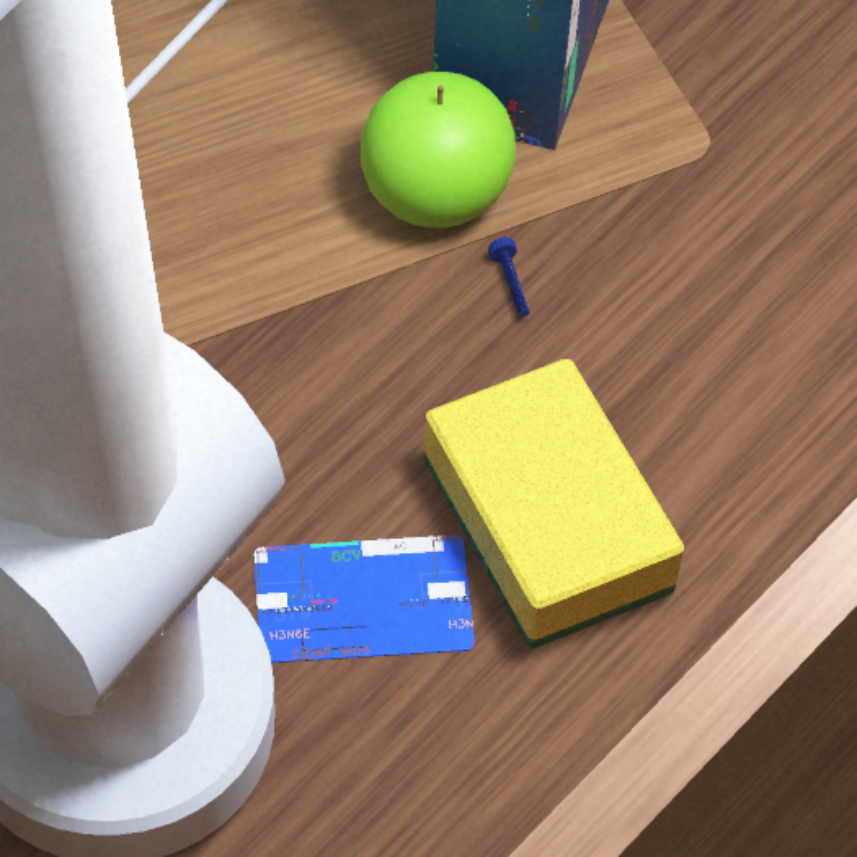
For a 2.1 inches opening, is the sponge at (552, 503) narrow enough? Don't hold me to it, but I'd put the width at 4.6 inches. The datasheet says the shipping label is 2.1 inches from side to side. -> No
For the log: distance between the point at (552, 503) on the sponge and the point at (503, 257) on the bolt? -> Close to 5.7 inches.
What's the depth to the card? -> It's about 42.9 inches away.
